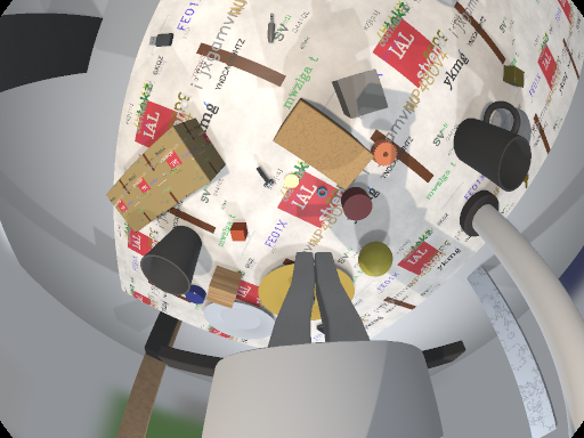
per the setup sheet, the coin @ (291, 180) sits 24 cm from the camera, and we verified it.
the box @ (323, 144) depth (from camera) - 14.1 cm
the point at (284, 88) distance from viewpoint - 18.8 cm
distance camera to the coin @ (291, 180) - 24 cm
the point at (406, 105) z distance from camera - 18.7 cm
